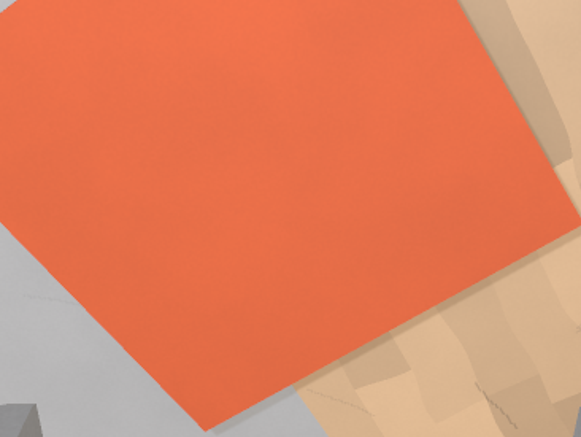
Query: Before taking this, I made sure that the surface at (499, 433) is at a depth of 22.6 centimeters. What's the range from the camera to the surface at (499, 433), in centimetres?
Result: 22.6 centimeters
